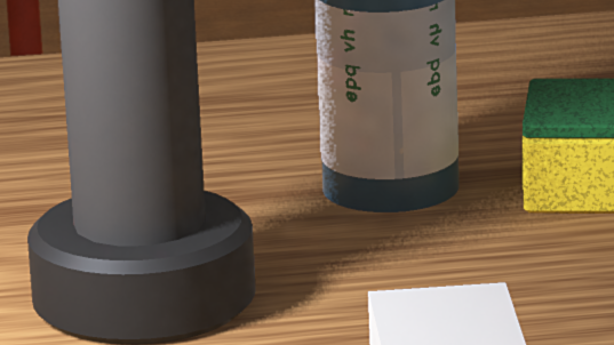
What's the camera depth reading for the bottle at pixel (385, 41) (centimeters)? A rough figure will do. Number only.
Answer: 149
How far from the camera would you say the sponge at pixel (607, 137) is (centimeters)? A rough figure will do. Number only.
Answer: 149
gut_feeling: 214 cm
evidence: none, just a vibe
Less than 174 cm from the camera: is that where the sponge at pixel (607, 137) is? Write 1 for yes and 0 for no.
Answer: 1
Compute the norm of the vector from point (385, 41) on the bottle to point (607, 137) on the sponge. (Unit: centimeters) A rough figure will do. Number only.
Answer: 10
